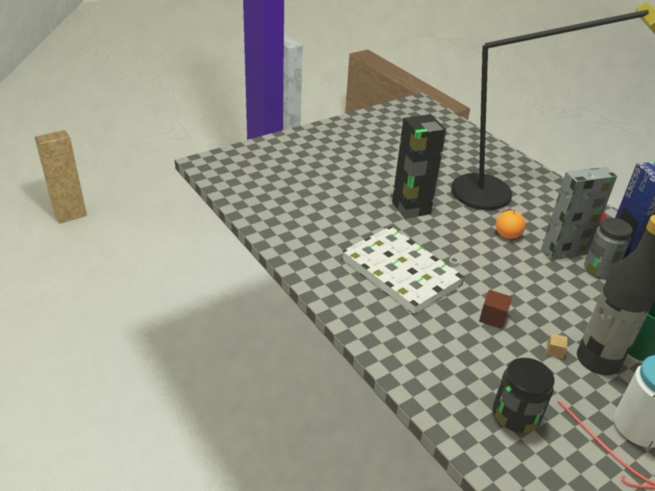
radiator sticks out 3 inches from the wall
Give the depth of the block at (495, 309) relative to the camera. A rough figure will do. 47 inches.
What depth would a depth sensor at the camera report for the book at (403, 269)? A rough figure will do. 51 inches.
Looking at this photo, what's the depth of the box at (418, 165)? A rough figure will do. 54 inches.
